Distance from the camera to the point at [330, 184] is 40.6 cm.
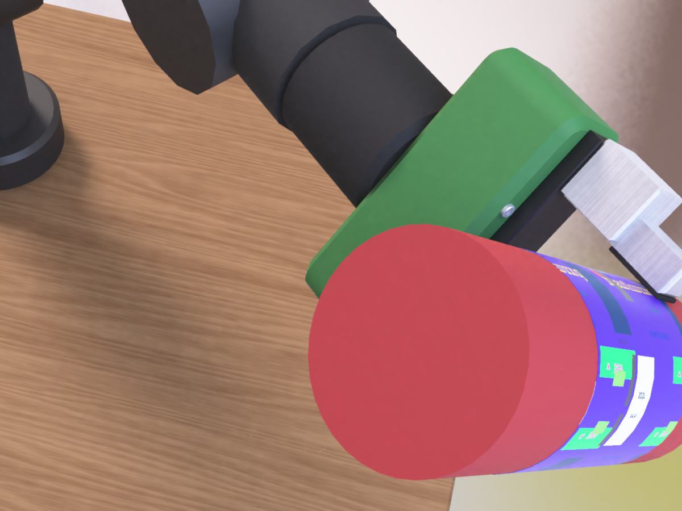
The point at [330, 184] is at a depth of 40.6 cm.
